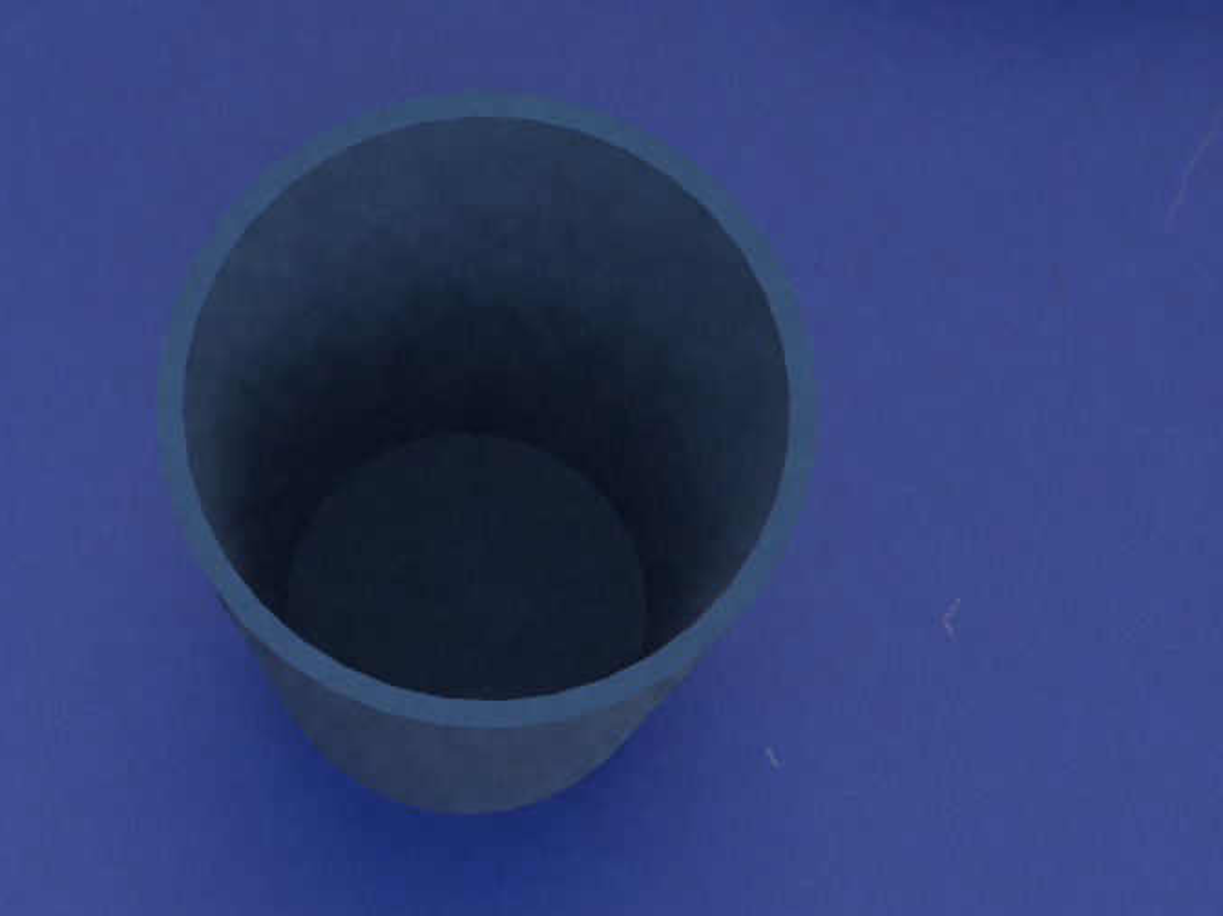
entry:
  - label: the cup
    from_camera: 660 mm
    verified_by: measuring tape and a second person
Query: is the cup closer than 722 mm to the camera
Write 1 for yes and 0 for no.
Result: 1
